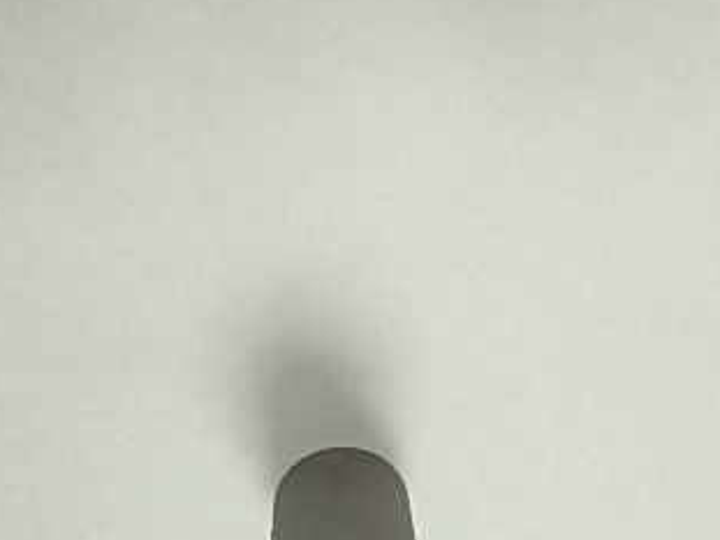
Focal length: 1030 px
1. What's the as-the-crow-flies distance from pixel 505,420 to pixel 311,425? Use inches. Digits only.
1.7
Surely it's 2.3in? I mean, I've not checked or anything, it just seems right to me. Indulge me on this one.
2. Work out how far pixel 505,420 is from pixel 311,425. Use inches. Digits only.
1.7
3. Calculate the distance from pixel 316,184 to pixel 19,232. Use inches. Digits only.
2.4
